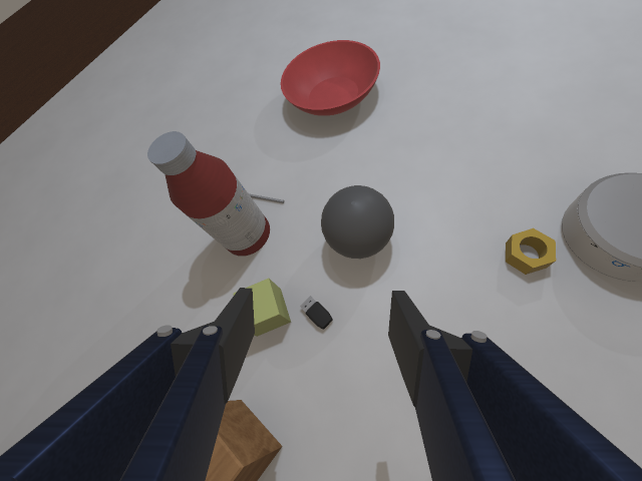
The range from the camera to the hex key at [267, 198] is 13.8 inches.
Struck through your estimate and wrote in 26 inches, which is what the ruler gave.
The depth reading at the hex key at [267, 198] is 26 inches.
